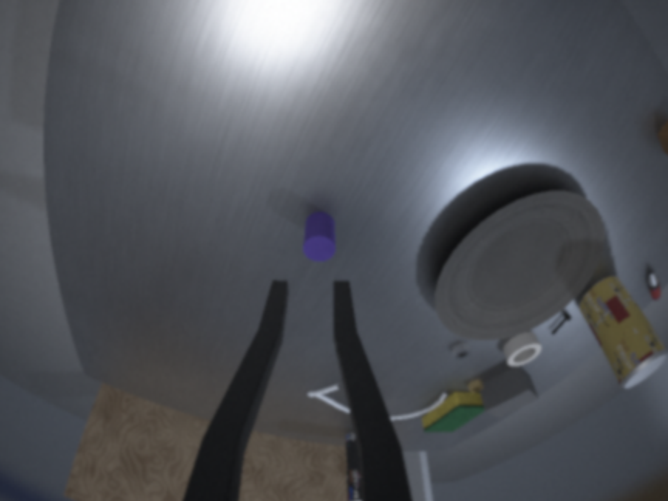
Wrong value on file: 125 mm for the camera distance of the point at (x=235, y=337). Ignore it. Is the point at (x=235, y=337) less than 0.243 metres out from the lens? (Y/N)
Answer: N
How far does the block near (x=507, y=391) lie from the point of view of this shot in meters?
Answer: around 0.388 metres
